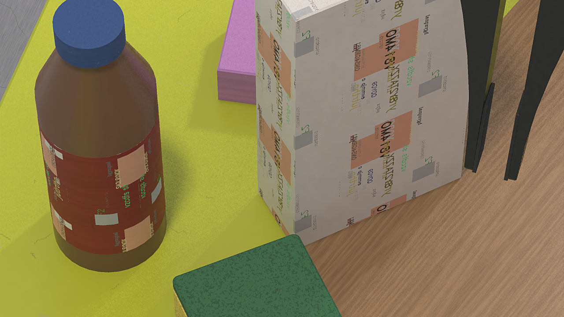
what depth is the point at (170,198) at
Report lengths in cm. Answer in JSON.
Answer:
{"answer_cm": 114}
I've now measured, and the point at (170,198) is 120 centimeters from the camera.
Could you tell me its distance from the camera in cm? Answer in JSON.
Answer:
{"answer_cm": 120}
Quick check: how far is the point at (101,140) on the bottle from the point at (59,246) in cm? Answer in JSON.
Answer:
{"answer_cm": 11}
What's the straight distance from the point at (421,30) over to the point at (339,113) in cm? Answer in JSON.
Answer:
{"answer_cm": 6}
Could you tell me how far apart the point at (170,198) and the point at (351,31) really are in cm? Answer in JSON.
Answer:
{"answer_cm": 18}
